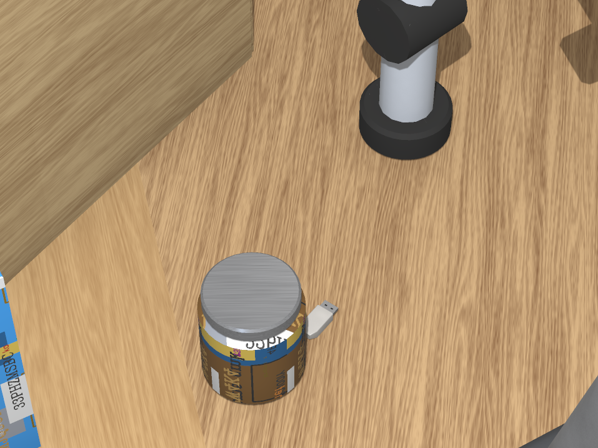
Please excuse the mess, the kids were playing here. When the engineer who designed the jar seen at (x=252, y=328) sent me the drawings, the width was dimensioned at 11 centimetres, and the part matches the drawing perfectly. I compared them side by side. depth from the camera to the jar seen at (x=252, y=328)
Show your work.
Actual size = 11.0 cm (given)
Edge pixels: (199, 328), (305, 328)
Apparent size = 305 − 199 = 106 px
Focal length ≈ 1690 px
Depth = focal length × actual size / apparent size = 1690 × 11.0 / 106 = 175.4 cm
